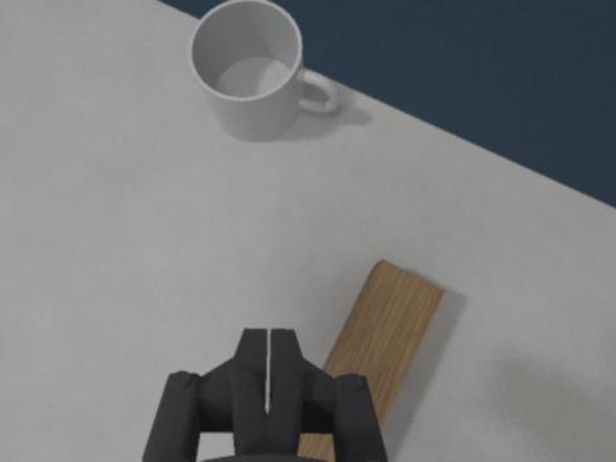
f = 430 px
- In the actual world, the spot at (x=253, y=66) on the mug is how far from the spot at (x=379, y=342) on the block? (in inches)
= 11.1
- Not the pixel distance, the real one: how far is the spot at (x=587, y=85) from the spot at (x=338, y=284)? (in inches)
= 57.1
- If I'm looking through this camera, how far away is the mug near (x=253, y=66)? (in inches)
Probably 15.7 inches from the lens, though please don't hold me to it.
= 16.4
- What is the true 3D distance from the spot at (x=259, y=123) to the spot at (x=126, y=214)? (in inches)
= 6
